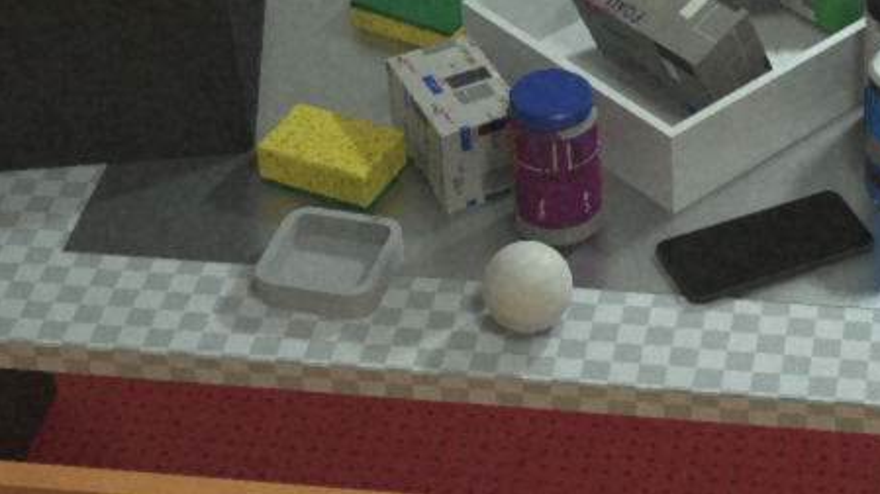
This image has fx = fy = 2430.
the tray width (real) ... 0.3 feet.
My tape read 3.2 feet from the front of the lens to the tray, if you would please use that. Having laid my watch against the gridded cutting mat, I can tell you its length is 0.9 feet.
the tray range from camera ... 3.2 feet.
